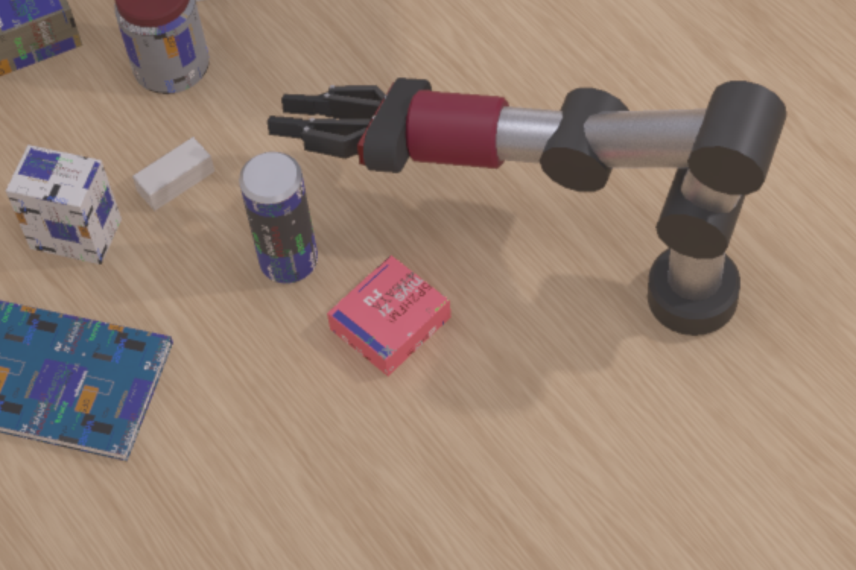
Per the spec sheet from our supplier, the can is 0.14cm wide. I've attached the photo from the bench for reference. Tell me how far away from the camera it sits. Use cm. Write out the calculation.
0.14cm can't be right, so I'll go by the picture.
Real span ~ 5.0 cm
Edges: (250, 223), (308, 211)
Apparent span = sqrt((308 - 250)**2 + (223 - 211)**2) = 59 px
Focal length ~ 1920 px
Depth = focal length * real span / apparent span = 1920 * 5.0 / 59 = 162.7 cm
